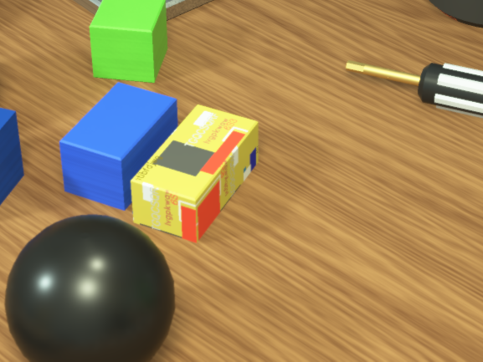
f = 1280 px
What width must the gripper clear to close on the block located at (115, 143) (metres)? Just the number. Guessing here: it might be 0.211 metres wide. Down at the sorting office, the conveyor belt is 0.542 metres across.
0.037
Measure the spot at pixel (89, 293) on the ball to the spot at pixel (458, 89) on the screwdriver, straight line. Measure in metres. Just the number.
0.255
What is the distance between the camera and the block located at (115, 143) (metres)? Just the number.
0.589
